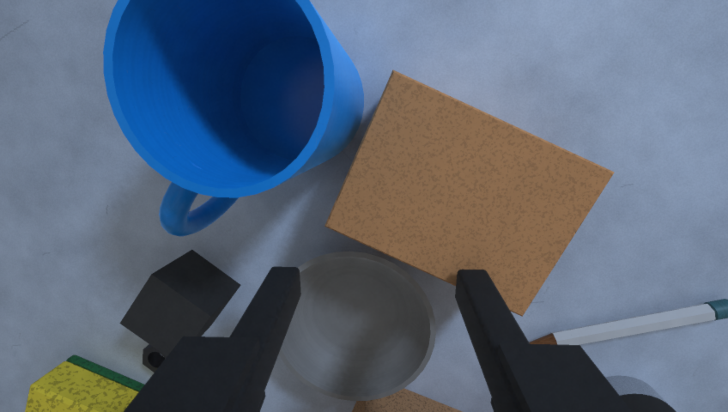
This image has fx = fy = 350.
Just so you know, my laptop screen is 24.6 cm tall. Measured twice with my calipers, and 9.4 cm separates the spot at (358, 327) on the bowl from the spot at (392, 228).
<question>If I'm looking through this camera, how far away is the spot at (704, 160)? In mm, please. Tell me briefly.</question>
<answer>It's 184 millimeters away.</answer>
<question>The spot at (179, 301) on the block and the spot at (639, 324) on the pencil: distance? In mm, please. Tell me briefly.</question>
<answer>It comes to 253 millimeters.</answer>
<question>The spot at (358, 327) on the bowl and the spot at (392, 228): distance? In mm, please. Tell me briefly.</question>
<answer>94 millimeters</answer>
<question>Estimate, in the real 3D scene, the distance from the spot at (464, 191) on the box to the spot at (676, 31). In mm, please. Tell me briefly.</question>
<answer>It comes to 138 millimeters.</answer>
